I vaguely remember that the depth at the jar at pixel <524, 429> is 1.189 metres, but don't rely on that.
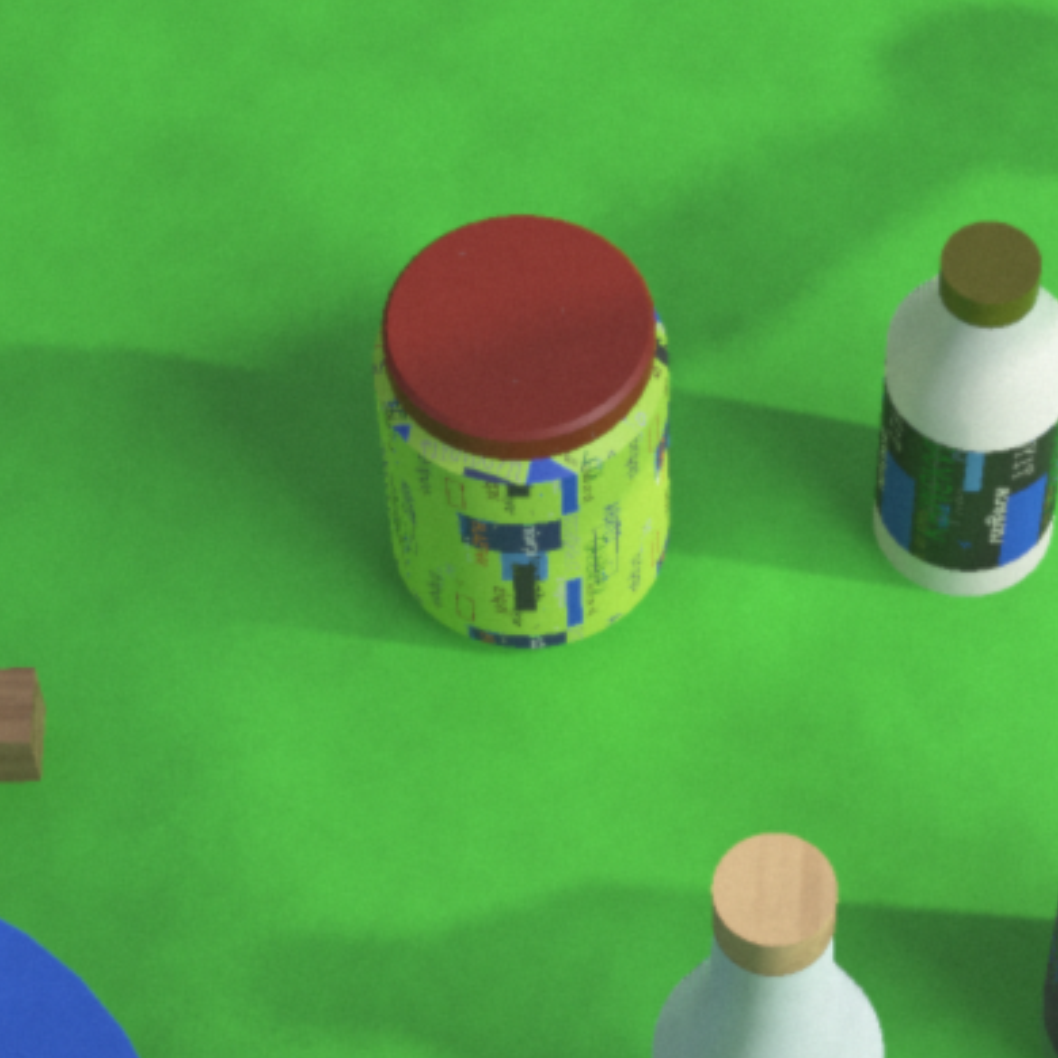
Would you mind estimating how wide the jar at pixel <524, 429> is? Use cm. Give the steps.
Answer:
Distance ≈ 119.1 cm
Edge pixels: (379, 434), (664, 428)
Apparent span = √((664 - 379)² + (434 - 428)²) = 285 px
Focal length ≈ 3990 px
Actual span = distance · apparent span / focal length = 119.1 · 285 / 3990 = 8.5 cm
